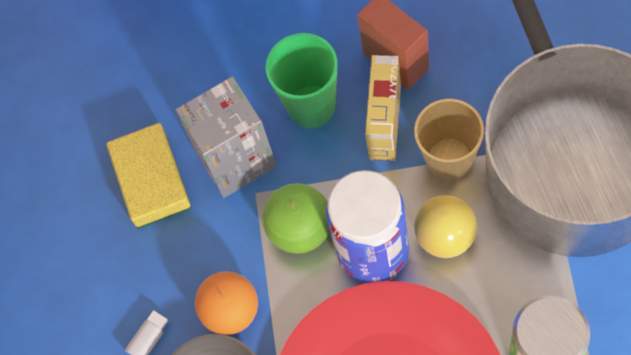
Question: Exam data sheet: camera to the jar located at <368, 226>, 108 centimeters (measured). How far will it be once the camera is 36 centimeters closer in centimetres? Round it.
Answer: 72

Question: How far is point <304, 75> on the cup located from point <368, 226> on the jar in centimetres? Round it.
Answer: 22

